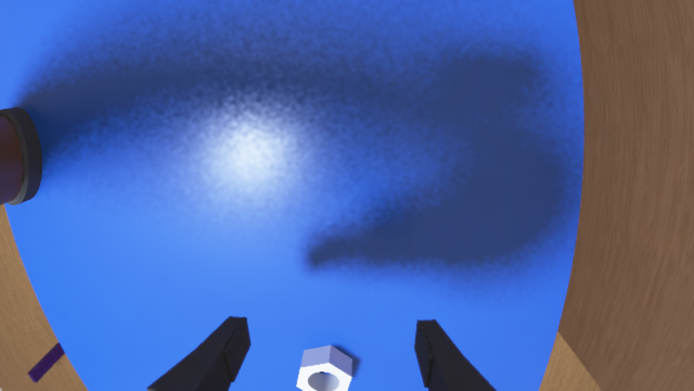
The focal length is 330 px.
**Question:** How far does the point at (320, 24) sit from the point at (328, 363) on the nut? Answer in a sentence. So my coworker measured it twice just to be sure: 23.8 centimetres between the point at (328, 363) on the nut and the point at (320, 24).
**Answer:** A straight line from the point at (328, 363) on the nut to the point at (320, 24) would be 23.8 centimetres long.

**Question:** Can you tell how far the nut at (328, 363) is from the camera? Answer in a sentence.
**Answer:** The camera sees the nut at (328, 363) at a depth of 22.9 centimetres.

